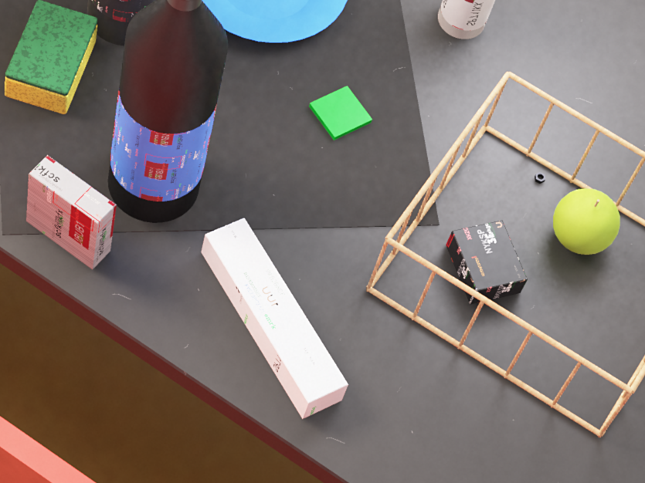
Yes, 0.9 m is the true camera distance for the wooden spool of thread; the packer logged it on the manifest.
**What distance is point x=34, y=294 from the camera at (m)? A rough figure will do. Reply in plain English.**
It's about 2.6 m away.

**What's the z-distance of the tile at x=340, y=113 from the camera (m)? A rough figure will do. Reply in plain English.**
Roughly 1.8 m.

